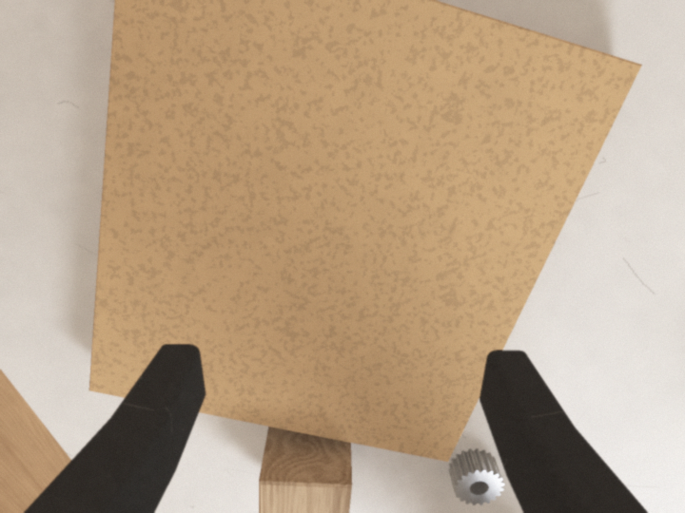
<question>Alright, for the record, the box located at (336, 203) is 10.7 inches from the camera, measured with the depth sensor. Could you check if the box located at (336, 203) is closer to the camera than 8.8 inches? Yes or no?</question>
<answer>no</answer>
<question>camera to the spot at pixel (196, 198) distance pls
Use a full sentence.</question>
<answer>Measured from the camera, the spot at pixel (196, 198) is 10.6 inches away.</answer>
